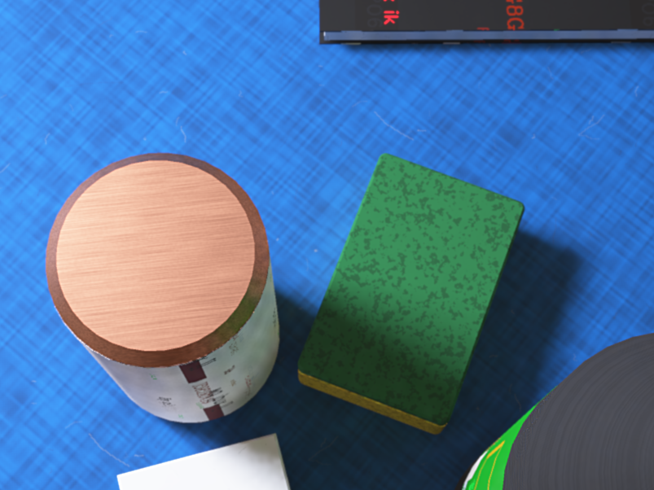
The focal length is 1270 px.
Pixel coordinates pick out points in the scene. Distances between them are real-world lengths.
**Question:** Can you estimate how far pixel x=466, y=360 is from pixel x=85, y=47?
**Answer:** 204 millimeters.

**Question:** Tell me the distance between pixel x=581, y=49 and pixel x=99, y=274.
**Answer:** 248 millimeters.

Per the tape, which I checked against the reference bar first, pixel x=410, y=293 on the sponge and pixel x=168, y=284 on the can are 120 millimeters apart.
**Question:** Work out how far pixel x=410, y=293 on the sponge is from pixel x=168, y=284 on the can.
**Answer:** 120 millimeters.

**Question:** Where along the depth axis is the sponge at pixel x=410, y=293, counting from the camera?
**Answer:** 456 millimeters.

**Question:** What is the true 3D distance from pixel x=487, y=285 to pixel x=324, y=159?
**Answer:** 88 millimeters.

